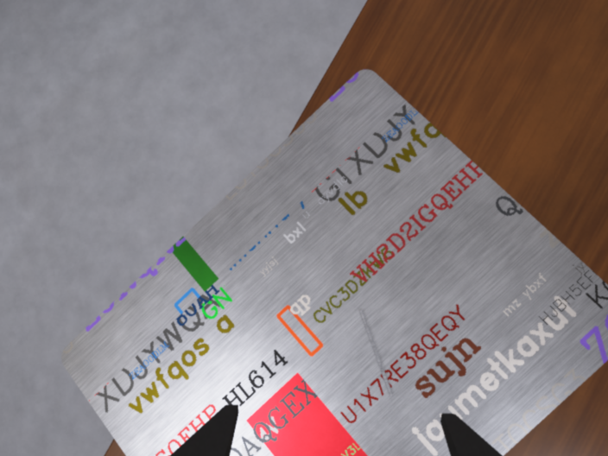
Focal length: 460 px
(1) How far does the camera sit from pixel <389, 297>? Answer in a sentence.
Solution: The z-distance from the camera to pixel <389, 297> is 0.405 m.
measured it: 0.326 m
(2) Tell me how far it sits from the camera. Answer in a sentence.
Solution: Pixel <389, 297> is at a depth of 0.326 m.
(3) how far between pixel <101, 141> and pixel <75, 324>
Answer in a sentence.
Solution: The Euclidean distance from pixel <101, 141> to pixel <75, 324> measures 0.378 m.
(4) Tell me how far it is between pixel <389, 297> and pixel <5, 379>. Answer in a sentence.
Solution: In the real scene, pixel <389, 297> and pixel <5, 379> are separated by 0.917 m, point to point.
